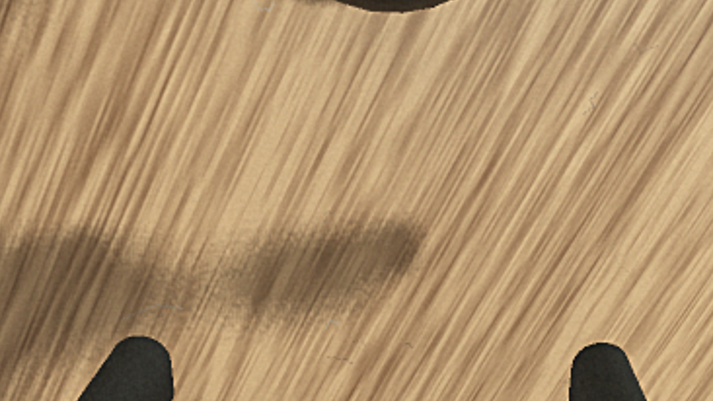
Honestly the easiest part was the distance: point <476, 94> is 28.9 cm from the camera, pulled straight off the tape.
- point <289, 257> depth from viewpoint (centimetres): 31.4
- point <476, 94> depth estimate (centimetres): 28.9
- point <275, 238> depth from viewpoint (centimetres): 31
